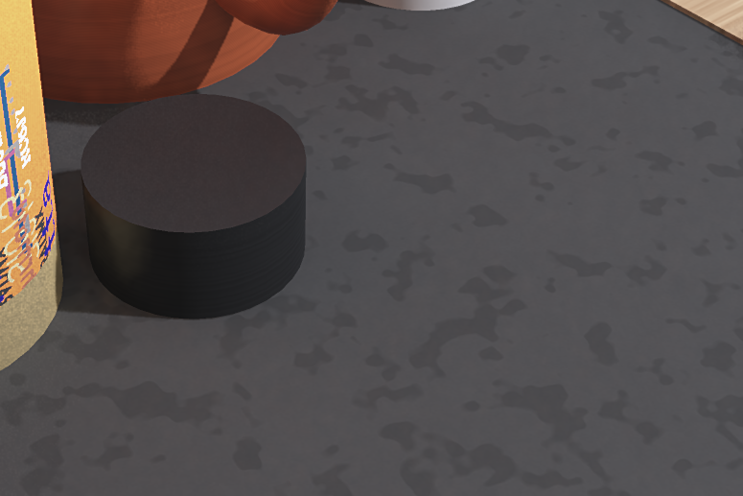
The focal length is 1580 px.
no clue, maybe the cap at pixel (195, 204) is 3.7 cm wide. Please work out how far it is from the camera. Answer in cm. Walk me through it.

Real span ≈ 4.2 cm
Endpoints: (84, 206), (305, 206)
Span in the image = 305 - 84 = 221 px
Depth = focal length · real span / span in the image = 1580 · 4.2 / 221 = 30.0 cm
